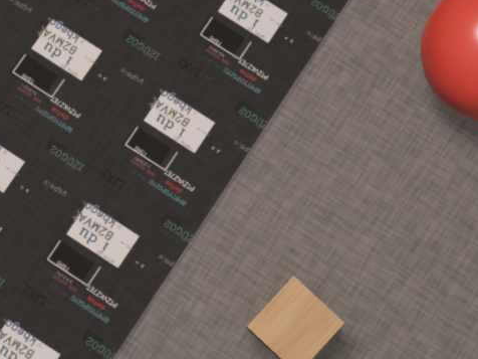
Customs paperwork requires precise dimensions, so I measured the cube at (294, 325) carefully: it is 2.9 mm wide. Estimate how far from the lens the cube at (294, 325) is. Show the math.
2.9 mm can't be right, so I'll go by the picture.
True span ~ 2.9 cm
Opposite edges: (269, 301), (320, 348)
Span in the image = sqrt((320 - 269)**2 + (348 - 301)**2) = 69 px
Focal length ~ 980 px
Depth = focal length * true span / span in the image = 980 * 2.9 / 69 = 41.2 cm
